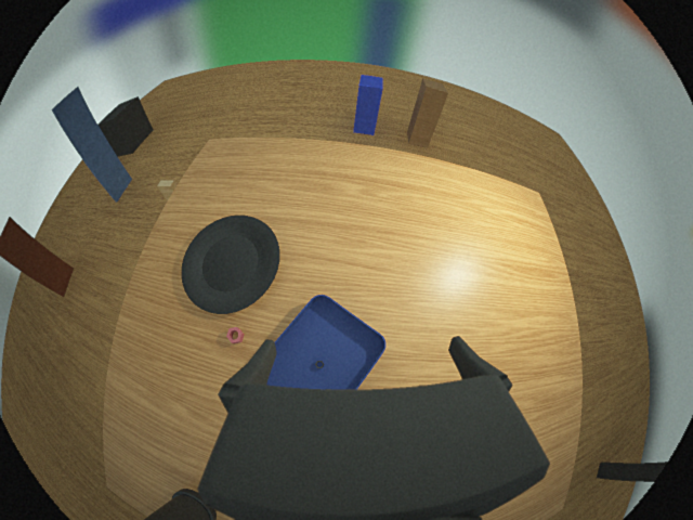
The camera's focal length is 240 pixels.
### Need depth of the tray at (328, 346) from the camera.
about 37.1 centimetres

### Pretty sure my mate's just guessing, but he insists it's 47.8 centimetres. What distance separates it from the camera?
about 37.1 centimetres

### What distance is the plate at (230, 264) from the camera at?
about 42 centimetres

